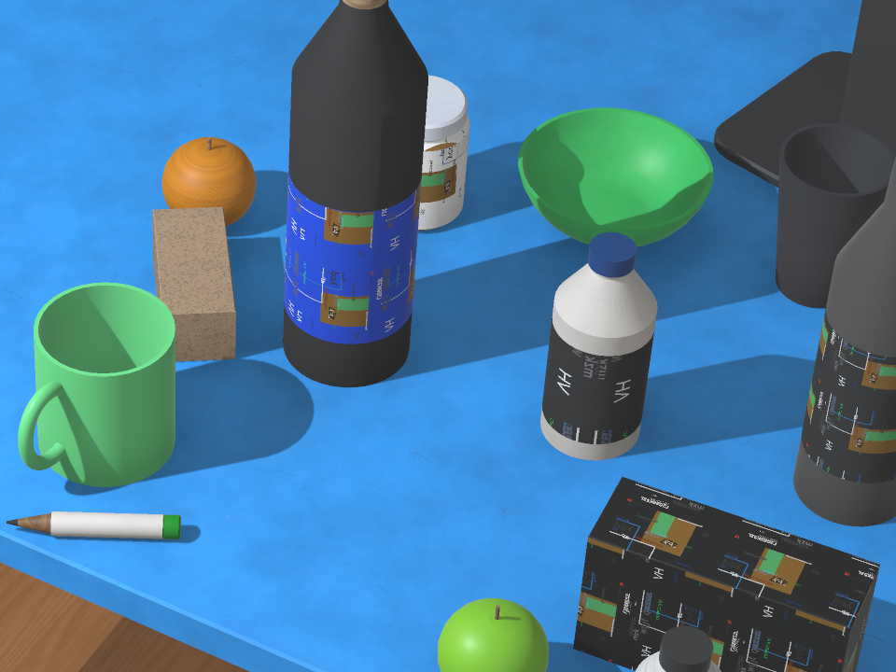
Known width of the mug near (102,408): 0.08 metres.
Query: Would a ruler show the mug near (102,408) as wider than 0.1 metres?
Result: no
